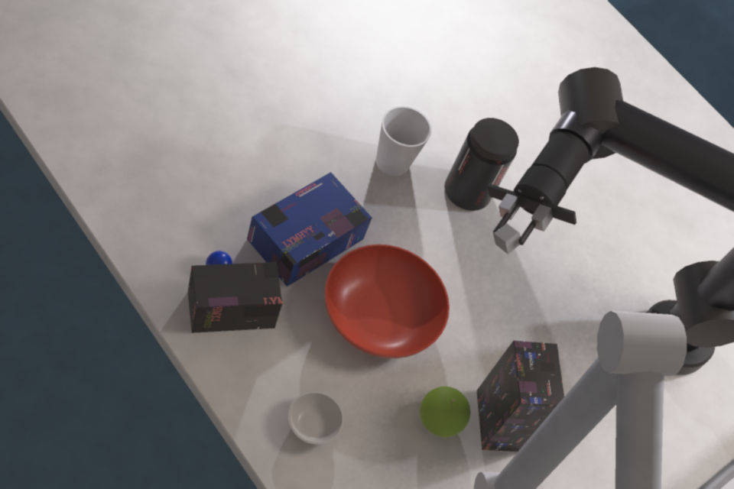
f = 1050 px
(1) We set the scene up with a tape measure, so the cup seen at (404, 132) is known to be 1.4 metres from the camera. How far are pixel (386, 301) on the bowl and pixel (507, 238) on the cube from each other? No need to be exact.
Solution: 0.2 metres.
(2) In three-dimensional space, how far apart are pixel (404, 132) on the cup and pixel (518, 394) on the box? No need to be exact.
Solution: 0.4 metres.
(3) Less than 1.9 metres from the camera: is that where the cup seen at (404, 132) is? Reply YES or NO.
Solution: YES.
